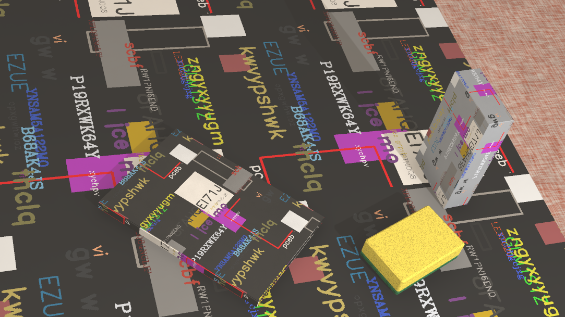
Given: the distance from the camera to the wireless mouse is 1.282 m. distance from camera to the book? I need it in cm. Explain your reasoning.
Actual span ≈ 22.6 cm
Opposite edges: (136, 165), (291, 262)
Span in the image = √((291 − 136)² + (262 − 165)²) = 183 px
Focal length ≈ 850 px
Depth = focal length × actual span / span in the image = 850 × 22.6 / 183 = 105.0 cm
